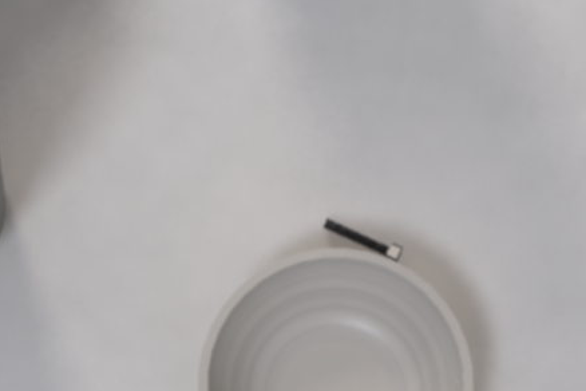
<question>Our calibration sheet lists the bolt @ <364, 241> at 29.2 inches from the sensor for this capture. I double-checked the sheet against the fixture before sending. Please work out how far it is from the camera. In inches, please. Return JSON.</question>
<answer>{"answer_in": 29.2}</answer>
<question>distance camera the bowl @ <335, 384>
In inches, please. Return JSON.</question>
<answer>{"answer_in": 28.6}</answer>
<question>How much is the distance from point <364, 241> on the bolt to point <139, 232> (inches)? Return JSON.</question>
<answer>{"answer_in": 3.5}</answer>
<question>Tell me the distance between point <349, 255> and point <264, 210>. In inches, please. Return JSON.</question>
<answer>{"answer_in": 2.1}</answer>
